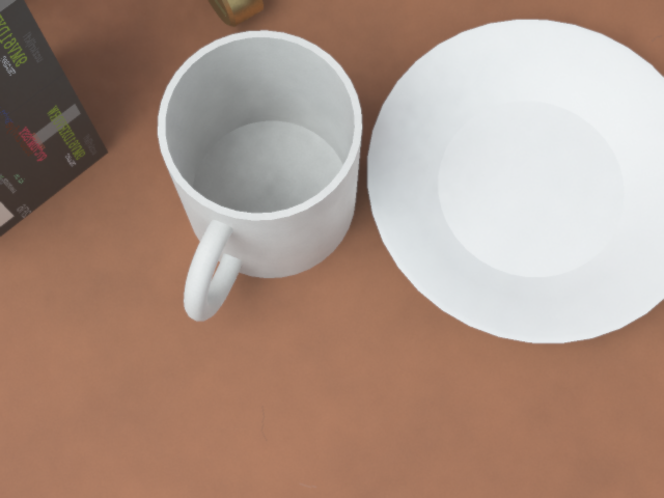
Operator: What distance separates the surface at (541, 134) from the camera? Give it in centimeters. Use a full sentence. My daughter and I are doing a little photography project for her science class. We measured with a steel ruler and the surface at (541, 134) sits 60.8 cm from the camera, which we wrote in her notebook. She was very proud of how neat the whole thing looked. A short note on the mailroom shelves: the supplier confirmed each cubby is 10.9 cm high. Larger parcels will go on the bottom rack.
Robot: Along the camera's viewing axis, the surface at (541, 134) is 60.8 cm out.
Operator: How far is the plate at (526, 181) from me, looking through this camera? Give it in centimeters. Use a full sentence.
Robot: The range from the camera to the plate at (526, 181) is 60 cm.
